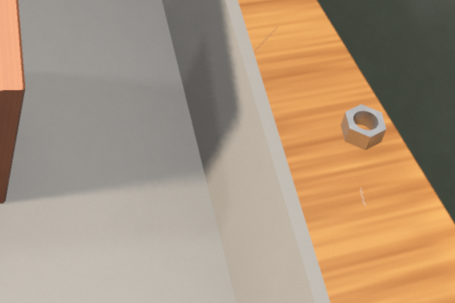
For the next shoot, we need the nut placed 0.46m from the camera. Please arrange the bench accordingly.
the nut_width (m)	0.018
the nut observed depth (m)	0.495
